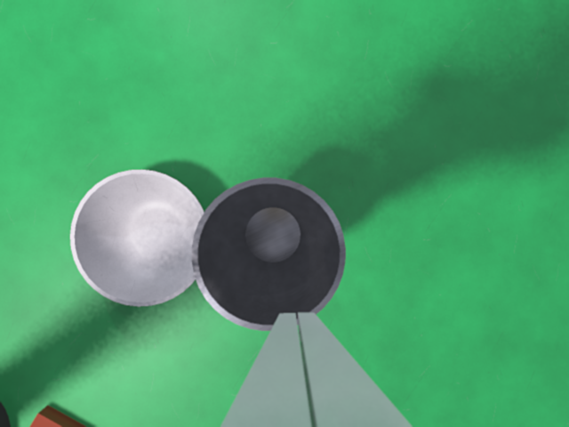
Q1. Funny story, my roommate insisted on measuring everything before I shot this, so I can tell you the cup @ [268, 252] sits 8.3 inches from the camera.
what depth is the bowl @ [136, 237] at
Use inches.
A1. 8.2 inches.

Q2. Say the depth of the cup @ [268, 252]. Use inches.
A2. Based on your figure, 8.3 inches.

